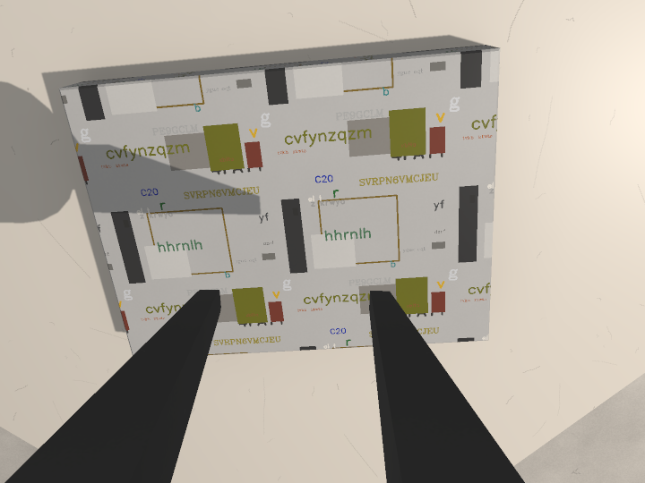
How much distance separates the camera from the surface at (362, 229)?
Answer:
21.3 cm.
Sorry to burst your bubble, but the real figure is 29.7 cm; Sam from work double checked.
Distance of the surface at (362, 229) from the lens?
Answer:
29.7 cm.
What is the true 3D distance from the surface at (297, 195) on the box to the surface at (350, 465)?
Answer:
23.1 cm.
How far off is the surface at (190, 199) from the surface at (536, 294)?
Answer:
22.4 cm.
